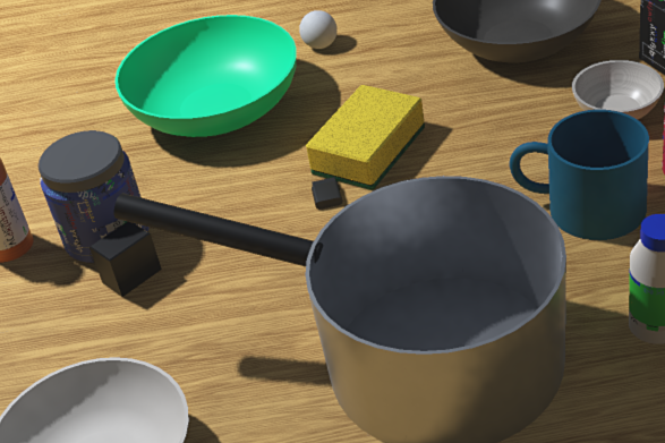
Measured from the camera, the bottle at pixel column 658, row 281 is 95 cm away.
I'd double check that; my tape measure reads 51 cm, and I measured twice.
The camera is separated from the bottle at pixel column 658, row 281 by 51 cm.
